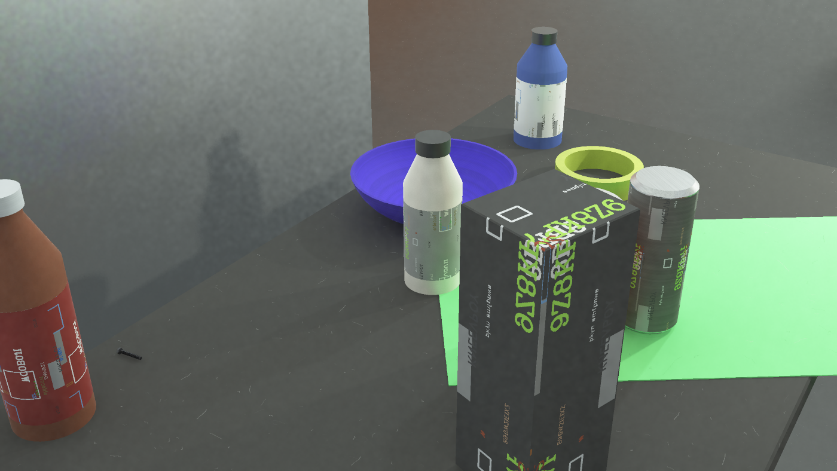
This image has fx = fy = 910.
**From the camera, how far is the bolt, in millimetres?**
Around 734 millimeters.

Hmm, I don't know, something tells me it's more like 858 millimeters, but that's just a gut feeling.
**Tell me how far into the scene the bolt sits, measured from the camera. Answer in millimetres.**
Around 734 millimeters.

